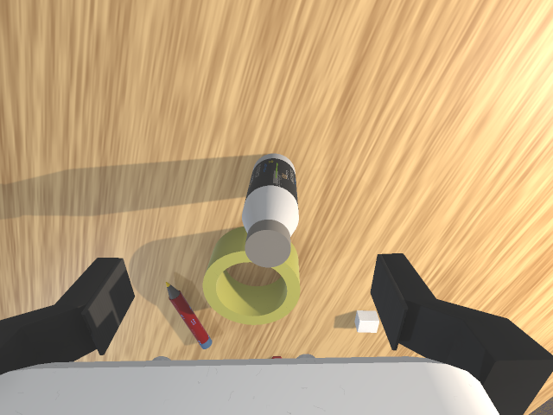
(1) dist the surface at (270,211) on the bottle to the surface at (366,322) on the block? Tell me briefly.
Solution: About 25.4 cm, straight-line.
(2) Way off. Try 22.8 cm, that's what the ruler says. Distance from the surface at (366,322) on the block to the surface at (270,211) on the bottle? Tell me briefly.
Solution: You said it's 22.8 cm.
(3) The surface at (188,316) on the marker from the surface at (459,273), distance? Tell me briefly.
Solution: It comes to 30.4 cm.
